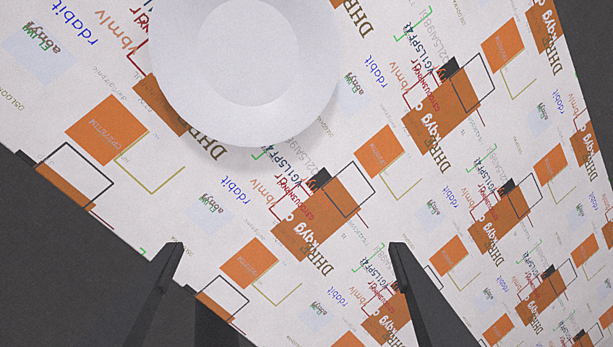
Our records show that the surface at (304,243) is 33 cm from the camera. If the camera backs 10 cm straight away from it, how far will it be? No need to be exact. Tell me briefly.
That comes to 43 cm.
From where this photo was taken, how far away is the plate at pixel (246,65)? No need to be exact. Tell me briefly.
The camera is 27 cm from the plate at pixel (246,65).
